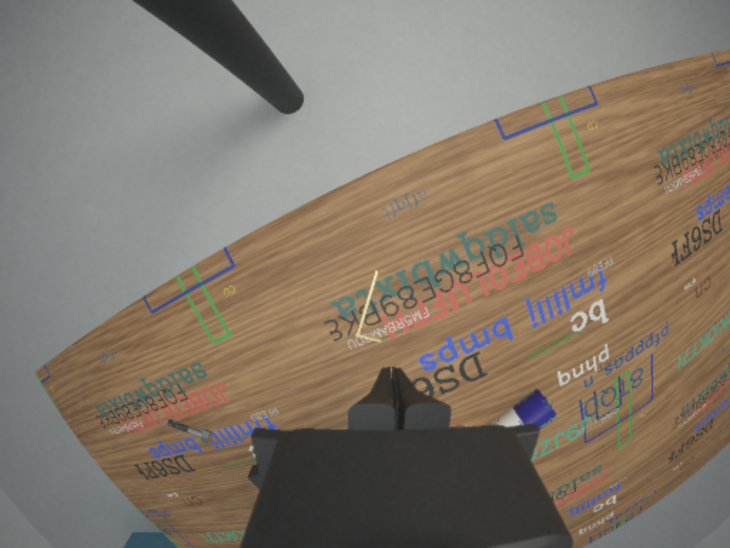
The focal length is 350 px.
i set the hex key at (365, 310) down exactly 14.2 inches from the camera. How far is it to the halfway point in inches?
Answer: 7.1
